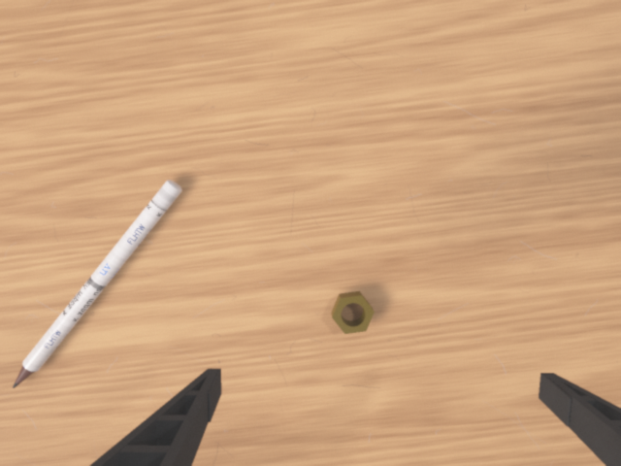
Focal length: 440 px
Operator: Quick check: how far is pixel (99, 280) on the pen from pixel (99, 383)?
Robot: about 0.061 metres
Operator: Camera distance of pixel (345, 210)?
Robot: about 0.234 metres
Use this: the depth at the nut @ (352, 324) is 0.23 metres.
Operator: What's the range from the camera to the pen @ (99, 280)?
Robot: about 0.226 metres
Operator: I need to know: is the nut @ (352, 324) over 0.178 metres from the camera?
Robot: yes
